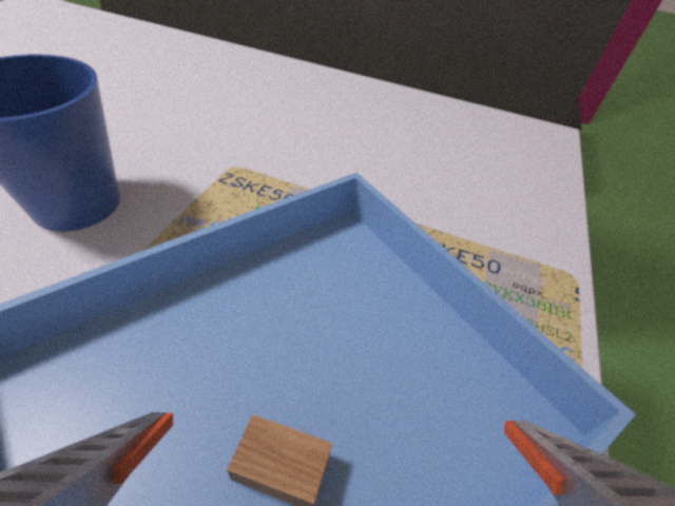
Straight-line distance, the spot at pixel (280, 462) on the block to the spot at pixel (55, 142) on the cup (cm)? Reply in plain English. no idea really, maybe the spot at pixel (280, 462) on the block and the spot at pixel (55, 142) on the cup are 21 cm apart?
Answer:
Straight-line distance, the spot at pixel (280, 462) on the block to the spot at pixel (55, 142) on the cup: 20.3 cm.
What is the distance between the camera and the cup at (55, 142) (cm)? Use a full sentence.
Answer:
The distance from the camera to the cup at (55, 142) is 22 cm.
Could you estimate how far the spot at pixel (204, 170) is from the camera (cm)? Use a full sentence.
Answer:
Along the camera's viewing axis, the spot at pixel (204, 170) is 32.7 cm out.
